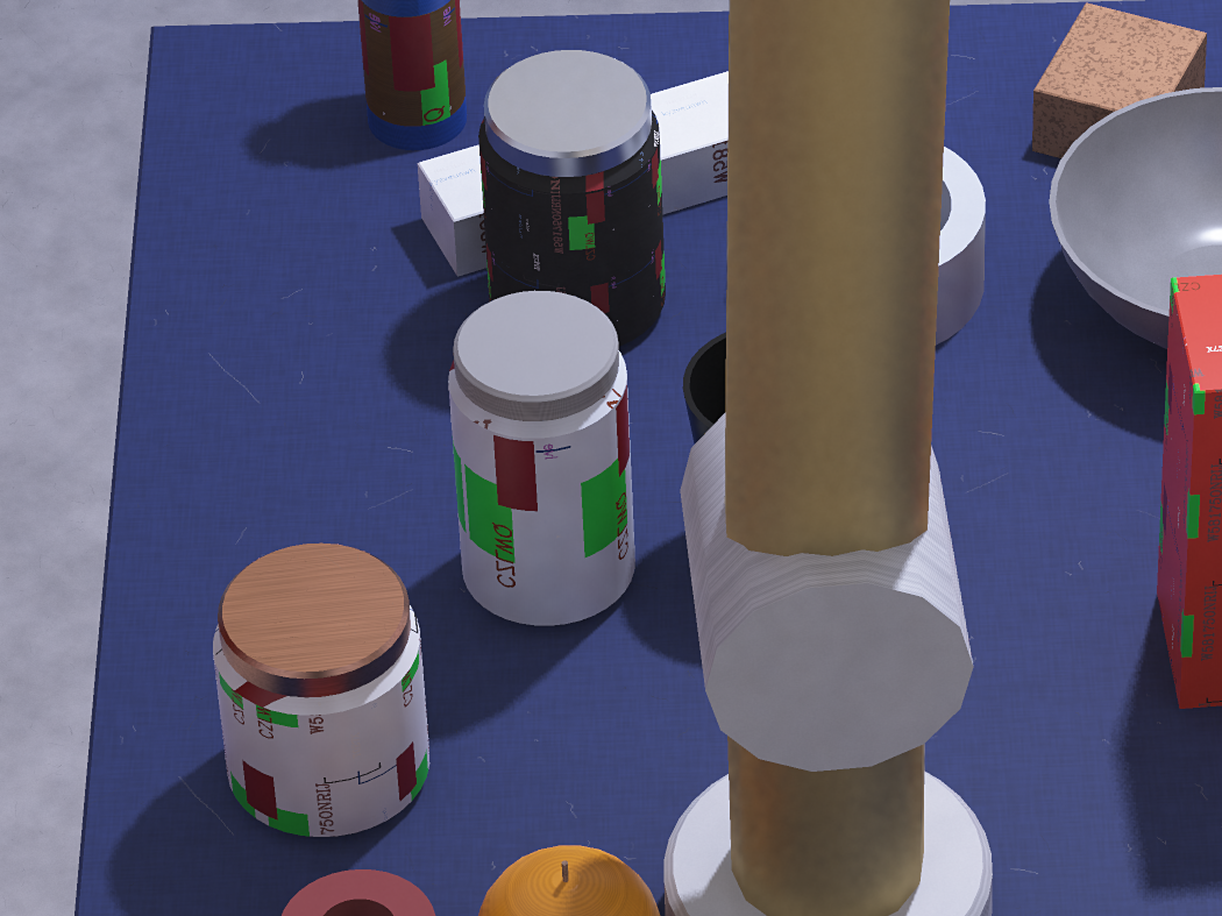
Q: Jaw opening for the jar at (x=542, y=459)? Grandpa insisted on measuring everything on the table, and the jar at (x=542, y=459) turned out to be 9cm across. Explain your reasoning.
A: True size ≈ 9.0 cm (your figure)
There's nothing to calculate: the width is 9.0 cm.
